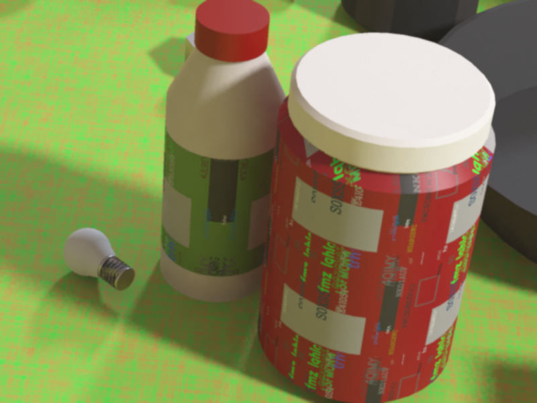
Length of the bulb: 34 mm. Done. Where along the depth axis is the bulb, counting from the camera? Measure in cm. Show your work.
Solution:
True size = 3.4 cm (from the question)
Endpoints: (70, 235), (124, 289)
Size in the image = √((124 − 70)² + (289 − 235)²) = 76 px
Focal length ≈ 1360 px
Depth = focal length × true size / size in the image = 1360 × 3.4 / 76 = 60.8 cm
